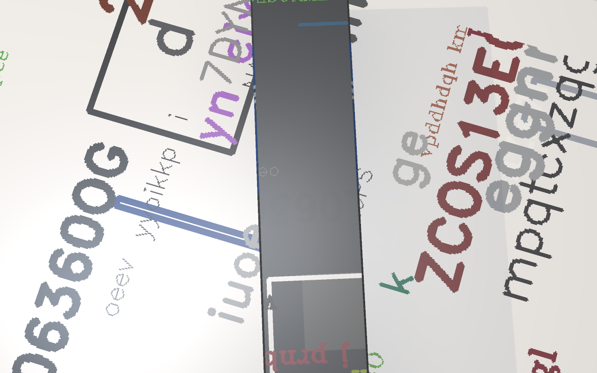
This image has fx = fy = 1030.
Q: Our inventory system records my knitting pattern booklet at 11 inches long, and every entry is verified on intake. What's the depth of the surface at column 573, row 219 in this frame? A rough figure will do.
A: That's 17 inches.
